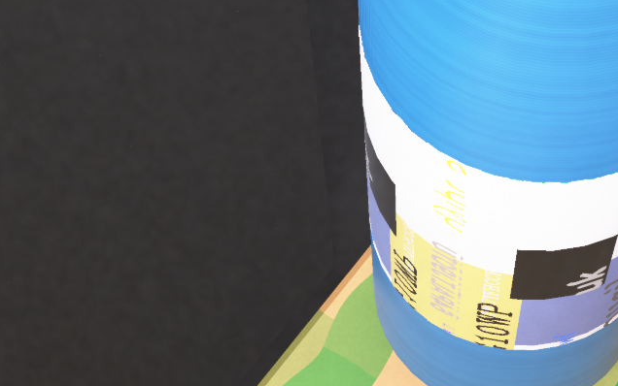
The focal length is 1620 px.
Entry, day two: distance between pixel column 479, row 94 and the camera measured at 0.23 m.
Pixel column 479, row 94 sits 0.23 m from the camera.
